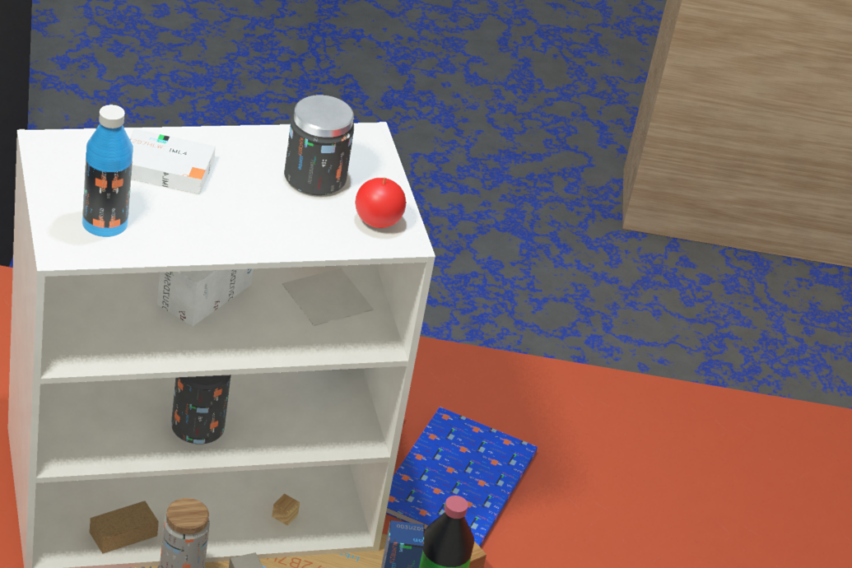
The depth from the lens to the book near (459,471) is 317 cm.
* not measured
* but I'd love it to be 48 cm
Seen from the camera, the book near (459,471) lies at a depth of 317 cm.
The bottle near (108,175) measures 6 cm across.
